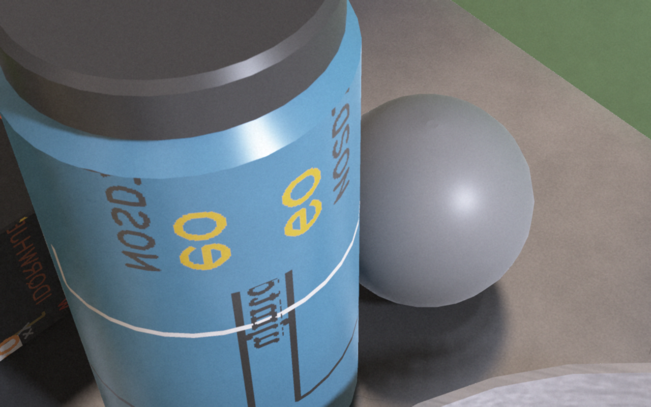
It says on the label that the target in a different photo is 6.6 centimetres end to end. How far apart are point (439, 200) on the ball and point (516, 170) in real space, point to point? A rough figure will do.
3 centimetres
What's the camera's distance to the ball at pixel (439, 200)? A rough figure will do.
28 centimetres
